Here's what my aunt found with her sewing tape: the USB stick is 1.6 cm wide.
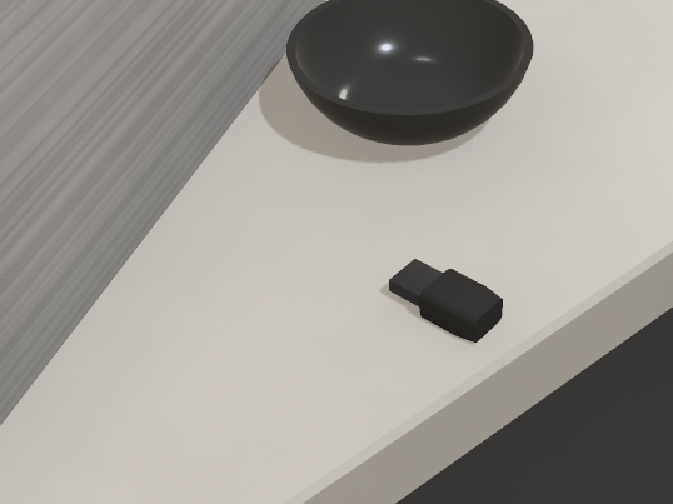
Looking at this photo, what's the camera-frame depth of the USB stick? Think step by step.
Real span = 1.6 cm, as given
Edges: (432, 321), (459, 272)
Span in pixels = sqrt((459 - 432)^2 + (321 - 272)^2) = 56 px
Focal length: about 1250 px
Depth = focal length * real span / span in pixels = 1250 * 1.6 / 56 = 35.7 cm
